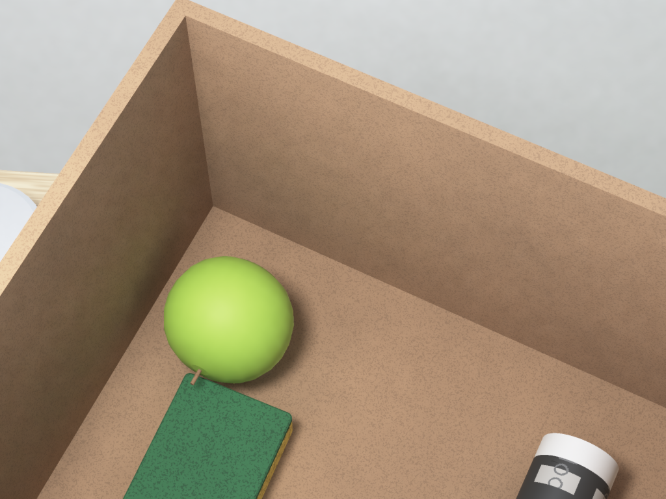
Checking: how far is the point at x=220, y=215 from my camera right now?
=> It's 906 millimeters away.
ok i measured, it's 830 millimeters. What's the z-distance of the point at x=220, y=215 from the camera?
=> 830 millimeters, going by the figure you gave.
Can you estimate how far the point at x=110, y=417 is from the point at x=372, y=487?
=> 156 millimeters
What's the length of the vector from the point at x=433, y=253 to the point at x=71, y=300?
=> I get 204 millimeters.
